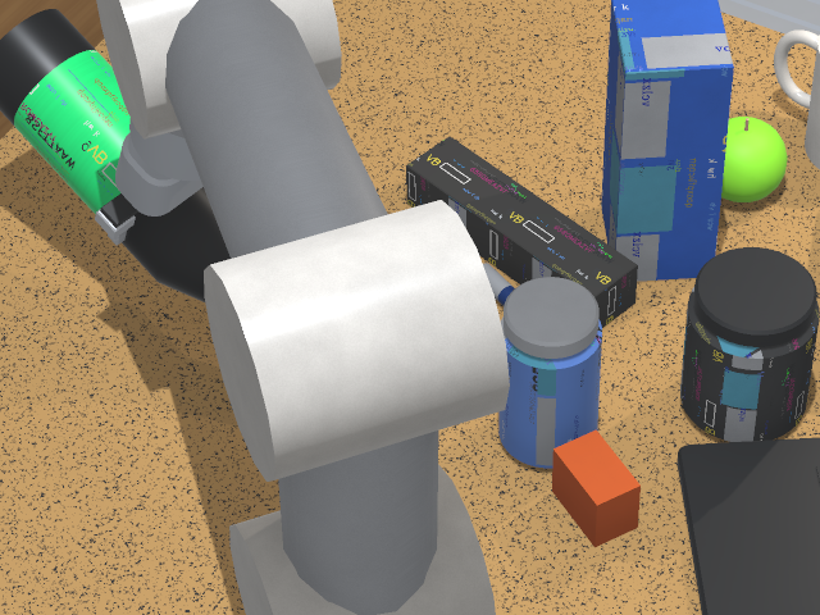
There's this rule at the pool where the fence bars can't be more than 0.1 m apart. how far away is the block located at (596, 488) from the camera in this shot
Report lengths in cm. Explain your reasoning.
True size ≈ 6.8 cm
Opposite edges: (563, 445), (628, 530)
Size in the image = √((628 − 563)² + (530 − 445)²) = 107 px
Focal length ≈ 2420 px
Depth = focal length × true size ÷ size in the image = 2420 × 6.8 ÷ 107 = 153.8 cm
